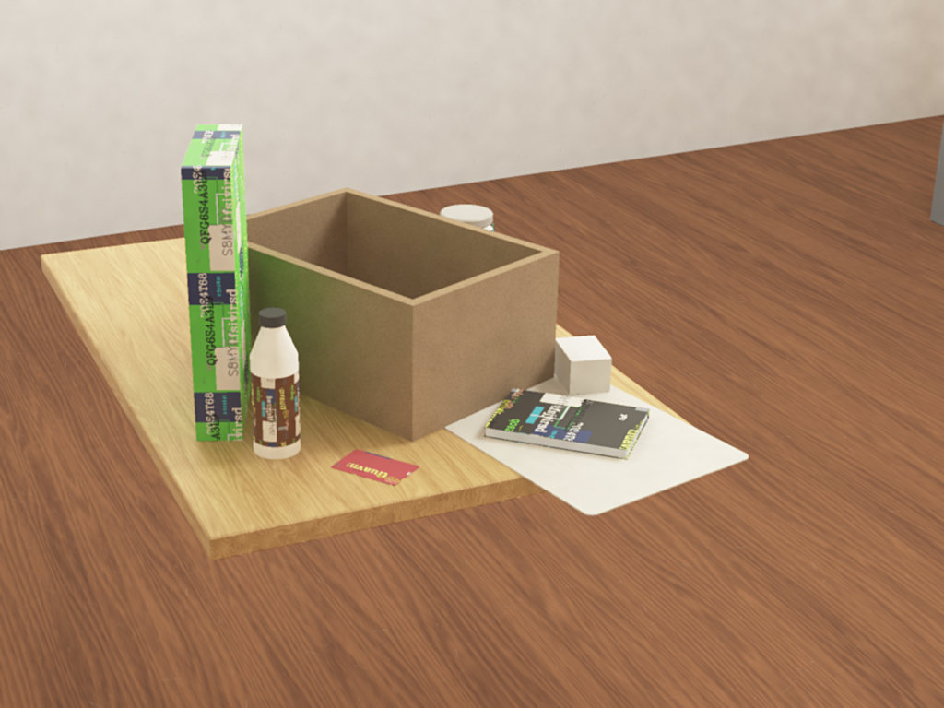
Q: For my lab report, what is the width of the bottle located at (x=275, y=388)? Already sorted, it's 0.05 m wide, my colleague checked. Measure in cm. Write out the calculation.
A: Physical size = 5.0 cm (as stated)
Answer: 5.0 cm
